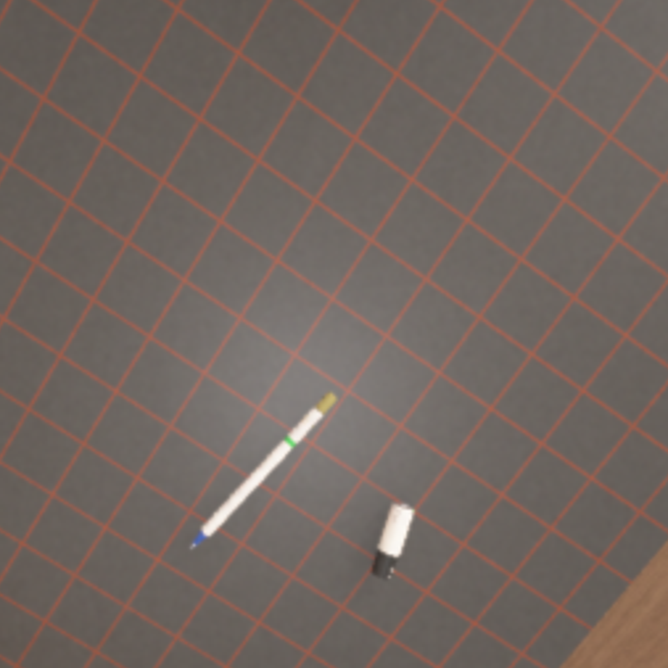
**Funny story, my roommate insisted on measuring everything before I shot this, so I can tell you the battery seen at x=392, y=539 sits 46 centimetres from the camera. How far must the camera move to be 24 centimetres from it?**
22 centimetres

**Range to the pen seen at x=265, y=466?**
45.6 centimetres

